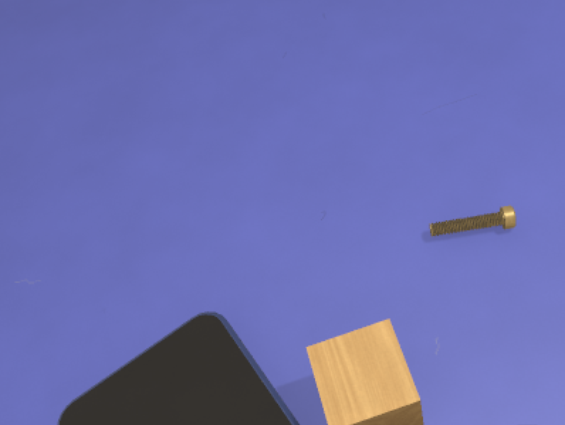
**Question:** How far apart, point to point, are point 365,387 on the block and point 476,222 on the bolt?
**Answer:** 3.5 in

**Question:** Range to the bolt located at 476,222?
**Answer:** 8.9 in

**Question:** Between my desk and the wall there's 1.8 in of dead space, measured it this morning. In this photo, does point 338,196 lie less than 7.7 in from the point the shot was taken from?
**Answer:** nope

